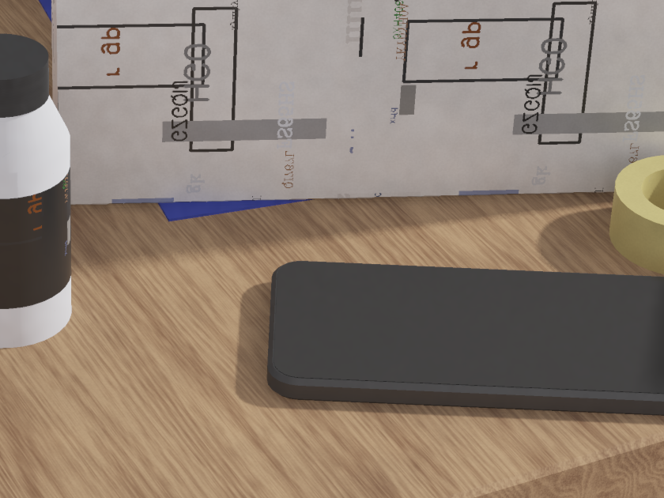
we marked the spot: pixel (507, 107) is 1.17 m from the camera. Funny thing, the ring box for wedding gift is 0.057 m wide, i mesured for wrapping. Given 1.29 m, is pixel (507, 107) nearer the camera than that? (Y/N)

Y.

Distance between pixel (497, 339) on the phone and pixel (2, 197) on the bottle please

About 0.216 m.

